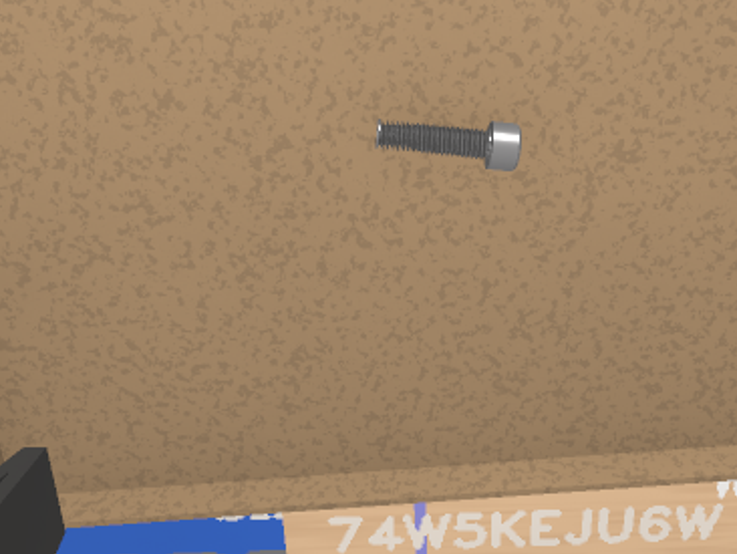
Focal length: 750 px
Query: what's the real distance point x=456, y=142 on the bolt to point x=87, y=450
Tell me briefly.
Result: Straight-line distance, point x=456, y=142 on the bolt to point x=87, y=450: 15.1 cm.
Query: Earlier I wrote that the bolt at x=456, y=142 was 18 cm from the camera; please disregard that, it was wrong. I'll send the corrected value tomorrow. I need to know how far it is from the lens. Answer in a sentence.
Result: Seen from the camera, the bolt at x=456, y=142 lies at a depth of 18.8 cm.
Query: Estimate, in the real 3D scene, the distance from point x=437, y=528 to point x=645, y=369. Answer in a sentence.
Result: Measured in 3D, the distance from point x=437, y=528 to point x=645, y=369 is 8.8 cm.
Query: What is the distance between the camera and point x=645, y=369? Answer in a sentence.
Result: Point x=645, y=369 has a depth from the camera of 22.8 cm.
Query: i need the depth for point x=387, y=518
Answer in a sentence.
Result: The range from the camera to point x=387, y=518 is 26 cm.
